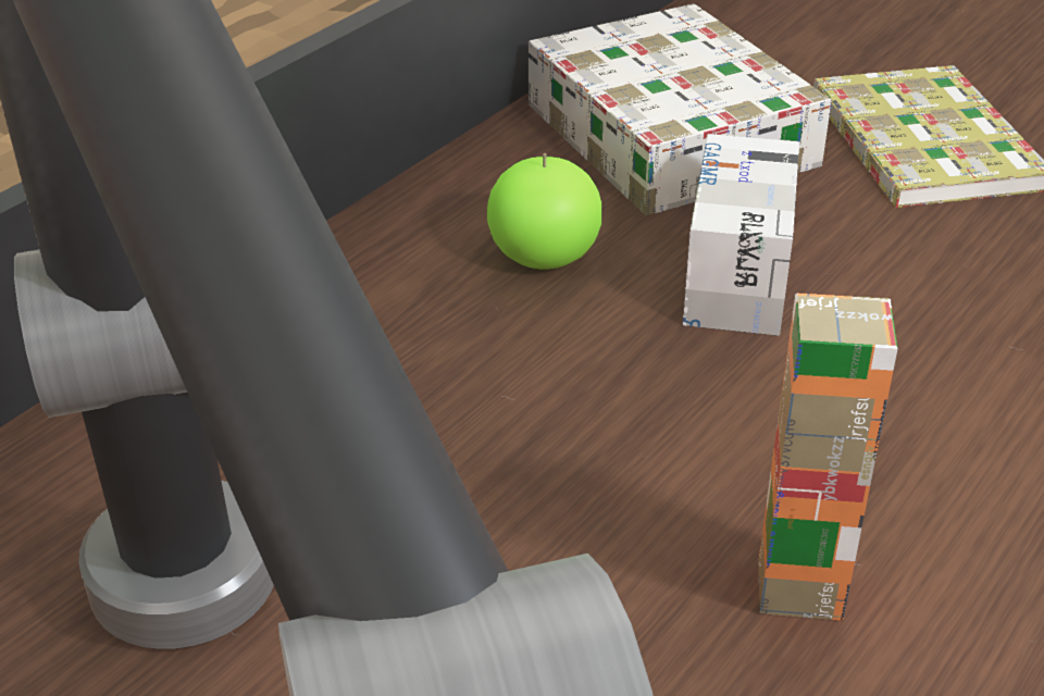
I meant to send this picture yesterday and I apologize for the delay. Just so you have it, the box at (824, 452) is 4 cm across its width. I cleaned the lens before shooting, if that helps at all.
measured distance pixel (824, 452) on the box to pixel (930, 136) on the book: 45 cm
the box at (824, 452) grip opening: 4 cm
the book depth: 94 cm
